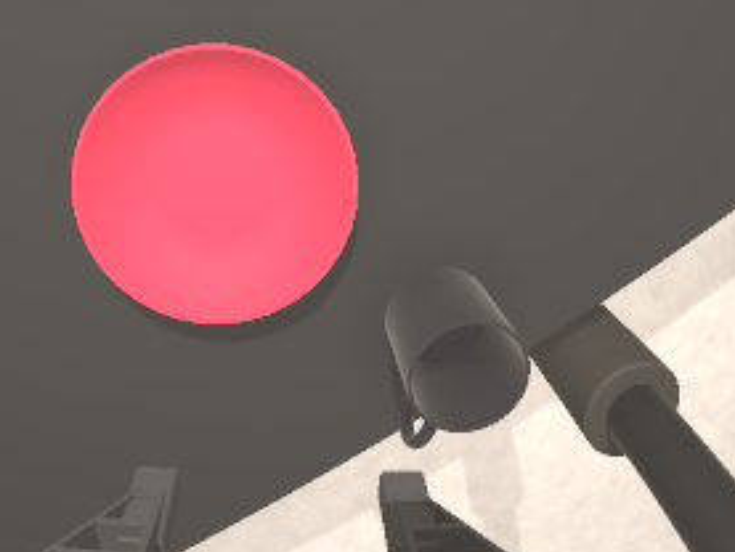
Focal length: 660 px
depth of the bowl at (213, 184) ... 0.418m
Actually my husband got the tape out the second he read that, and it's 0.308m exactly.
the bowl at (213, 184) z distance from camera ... 0.308m
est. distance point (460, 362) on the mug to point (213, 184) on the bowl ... 0.158m
